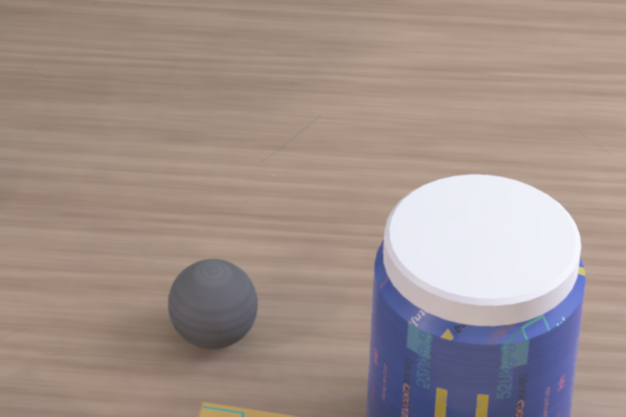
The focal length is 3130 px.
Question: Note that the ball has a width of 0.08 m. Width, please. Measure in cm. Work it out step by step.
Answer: Physical size ≈ 8.0 cm, as given
Answer: 8.0 cm
